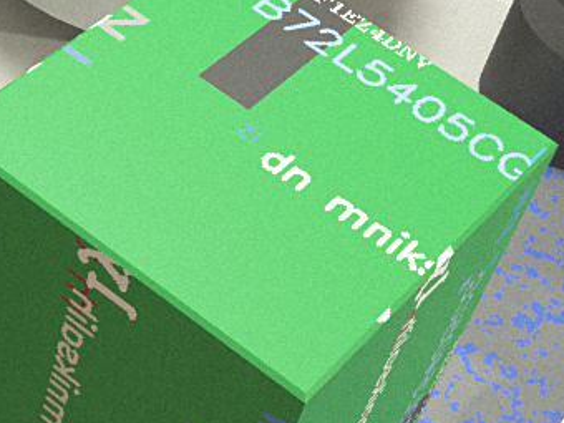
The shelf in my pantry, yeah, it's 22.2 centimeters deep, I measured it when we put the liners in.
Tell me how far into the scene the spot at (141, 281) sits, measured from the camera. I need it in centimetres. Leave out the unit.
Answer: 24.3
